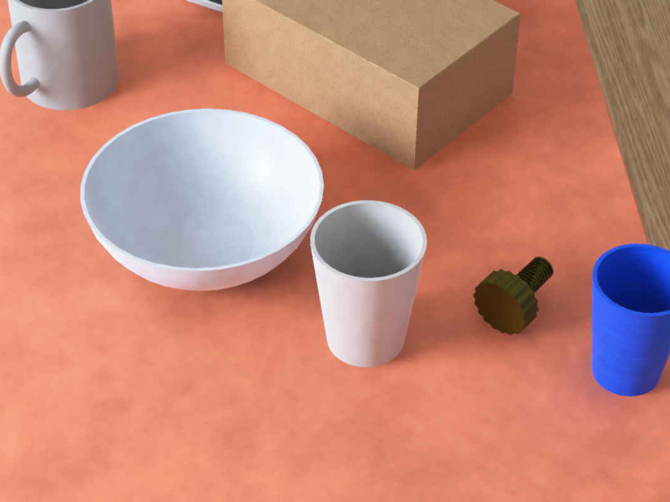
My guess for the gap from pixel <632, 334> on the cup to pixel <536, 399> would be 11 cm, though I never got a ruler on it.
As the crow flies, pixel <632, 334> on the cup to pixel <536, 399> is 9.5 cm.
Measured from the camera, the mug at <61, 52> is 138.6 cm away.
